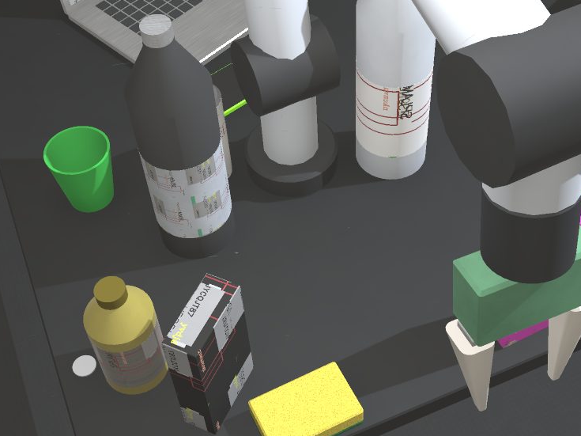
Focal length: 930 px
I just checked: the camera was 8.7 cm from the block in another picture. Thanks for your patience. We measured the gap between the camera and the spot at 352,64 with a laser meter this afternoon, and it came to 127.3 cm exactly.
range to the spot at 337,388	93.8 cm
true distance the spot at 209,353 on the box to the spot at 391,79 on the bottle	36.6 cm
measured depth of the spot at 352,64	127.3 cm
